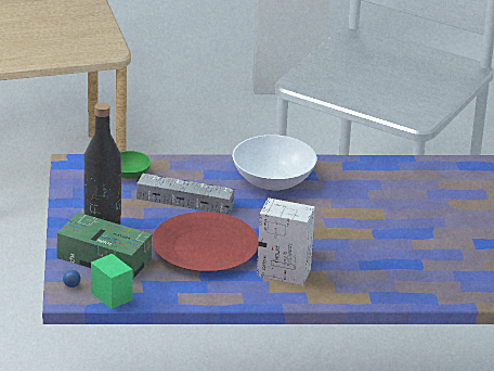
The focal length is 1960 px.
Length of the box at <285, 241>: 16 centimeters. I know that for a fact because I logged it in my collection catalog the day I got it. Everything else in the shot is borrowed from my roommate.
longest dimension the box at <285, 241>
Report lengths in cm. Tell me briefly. 16 centimeters end to end.
